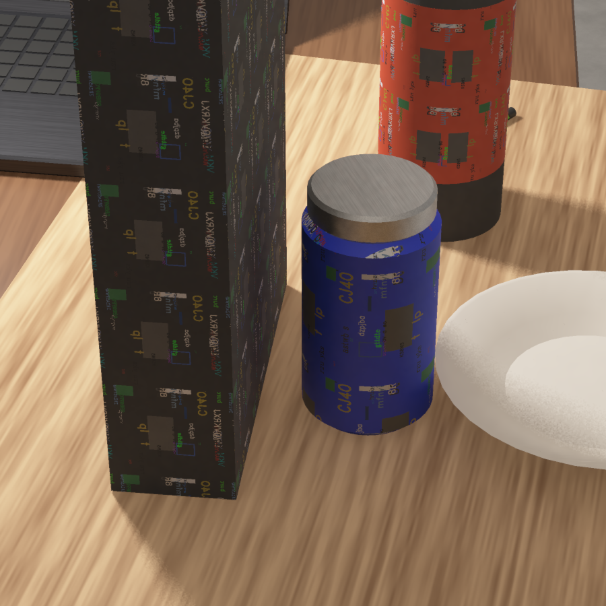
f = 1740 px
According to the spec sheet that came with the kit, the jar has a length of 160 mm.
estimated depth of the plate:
1055 mm
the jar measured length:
160 mm
